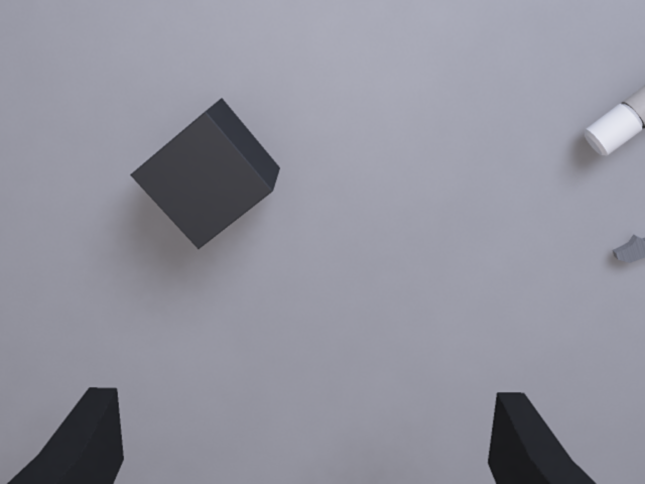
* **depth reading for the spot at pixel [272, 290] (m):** 0.196
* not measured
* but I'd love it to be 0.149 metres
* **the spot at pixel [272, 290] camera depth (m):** 0.196
